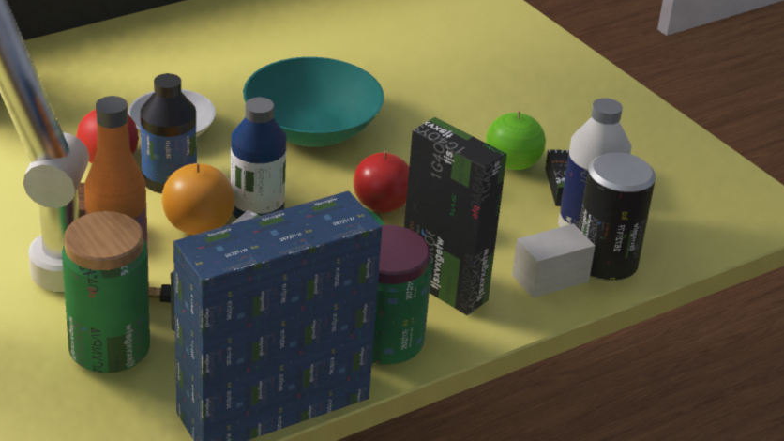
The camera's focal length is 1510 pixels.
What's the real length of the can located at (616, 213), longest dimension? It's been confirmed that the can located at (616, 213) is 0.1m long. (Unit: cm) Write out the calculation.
Physical size ≈ 10.0 cm (given)
So the length is 10.0 cm.
